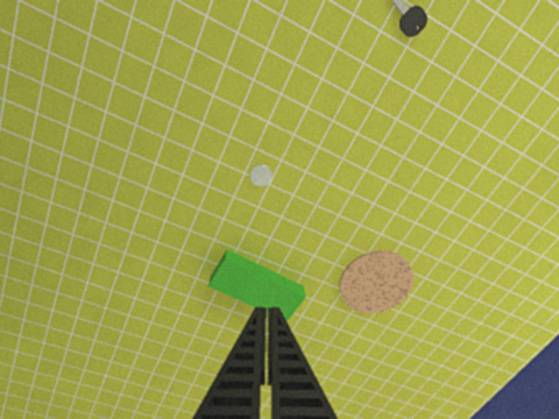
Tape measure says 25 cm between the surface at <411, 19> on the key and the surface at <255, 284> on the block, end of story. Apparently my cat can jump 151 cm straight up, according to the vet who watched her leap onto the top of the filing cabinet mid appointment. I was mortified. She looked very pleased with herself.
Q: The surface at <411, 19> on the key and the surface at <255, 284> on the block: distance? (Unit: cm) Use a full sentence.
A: The segment joining the surface at <411, 19> on the key and the surface at <255, 284> on the block has a length of 25 cm.
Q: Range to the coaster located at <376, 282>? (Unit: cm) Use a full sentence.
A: The coaster located at <376, 282> has a depth from the camera of 31.4 cm.
